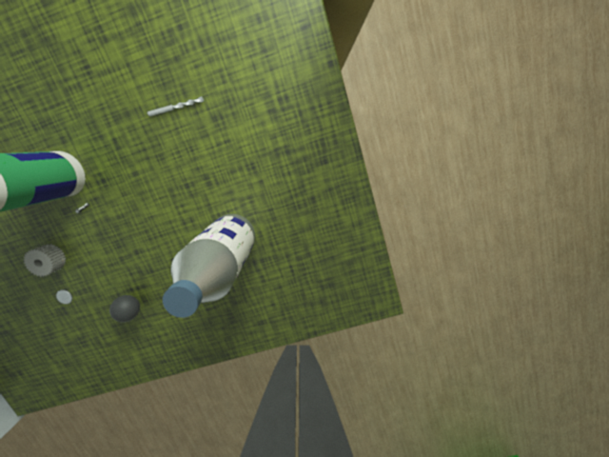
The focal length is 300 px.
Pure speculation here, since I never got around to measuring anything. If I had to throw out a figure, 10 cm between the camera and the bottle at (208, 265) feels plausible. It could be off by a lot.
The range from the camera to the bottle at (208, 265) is 29 cm.
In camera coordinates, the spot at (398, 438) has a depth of 156 cm.
